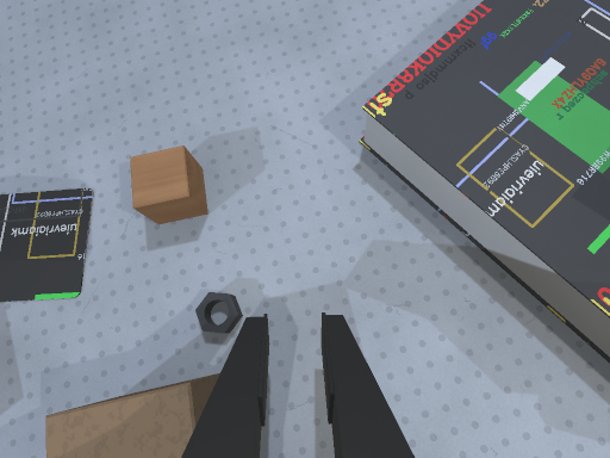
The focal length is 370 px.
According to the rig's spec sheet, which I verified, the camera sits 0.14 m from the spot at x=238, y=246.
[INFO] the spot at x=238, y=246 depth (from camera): 0.14 m.
